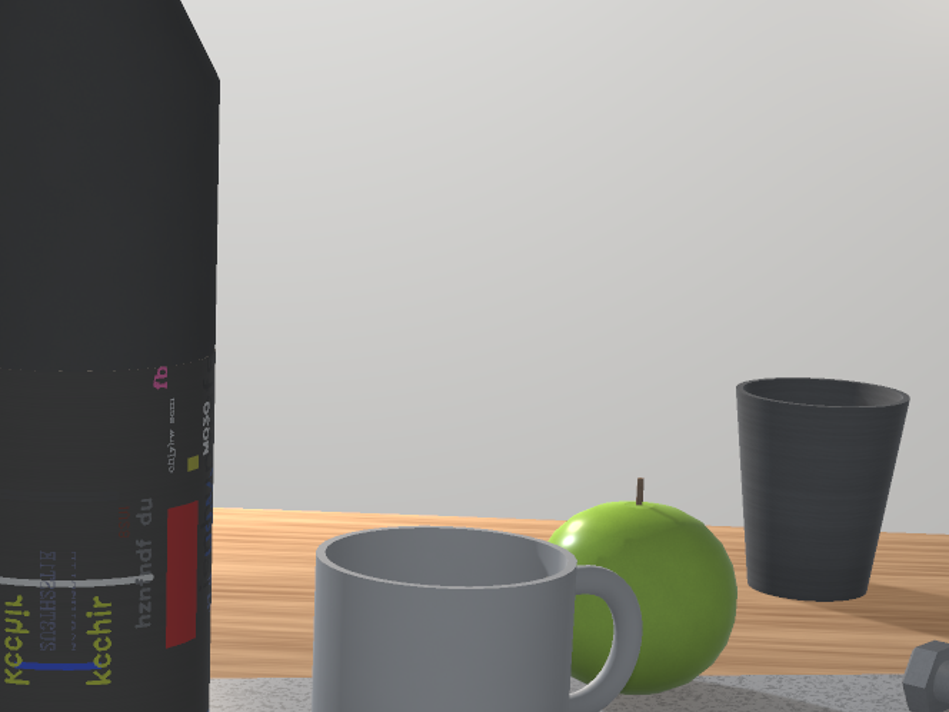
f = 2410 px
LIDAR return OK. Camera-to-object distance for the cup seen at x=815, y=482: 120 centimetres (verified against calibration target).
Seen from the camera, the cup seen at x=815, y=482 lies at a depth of 120 centimetres.
